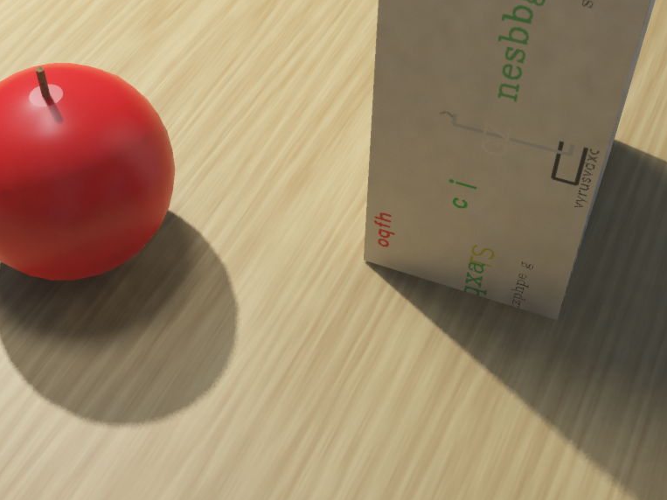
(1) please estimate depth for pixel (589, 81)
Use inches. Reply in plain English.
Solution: Pixel (589, 81) is at a depth of 10.5 inches.
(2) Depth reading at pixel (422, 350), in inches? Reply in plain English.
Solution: The distance from the camera to pixel (422, 350) is 13 inches.
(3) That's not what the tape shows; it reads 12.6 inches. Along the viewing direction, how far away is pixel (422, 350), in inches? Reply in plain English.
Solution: Measured from the camera, pixel (422, 350) is 12.6 inches away.
